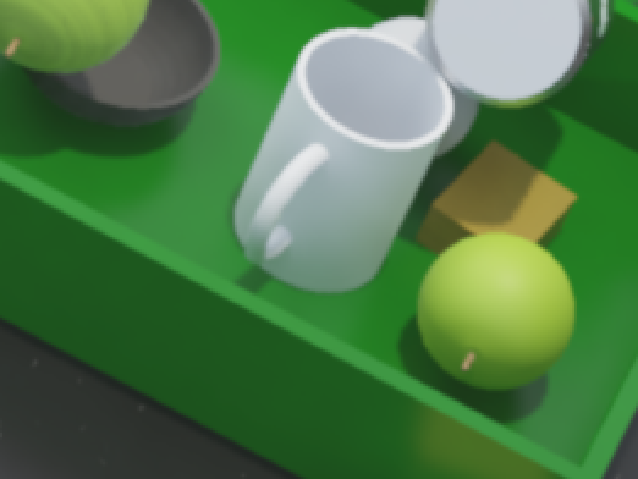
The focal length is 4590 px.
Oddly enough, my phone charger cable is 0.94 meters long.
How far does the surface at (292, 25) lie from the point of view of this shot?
2.18 meters

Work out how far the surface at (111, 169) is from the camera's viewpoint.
2.08 meters

